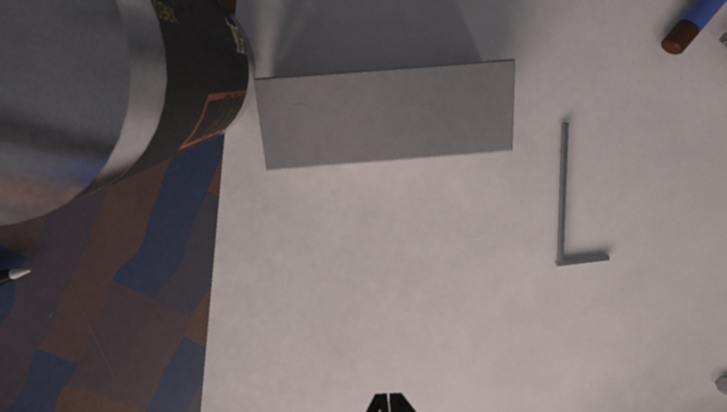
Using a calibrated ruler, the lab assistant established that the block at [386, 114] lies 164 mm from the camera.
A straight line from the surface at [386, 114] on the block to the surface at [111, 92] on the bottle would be 104 mm long.
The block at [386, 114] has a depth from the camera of 164 mm.
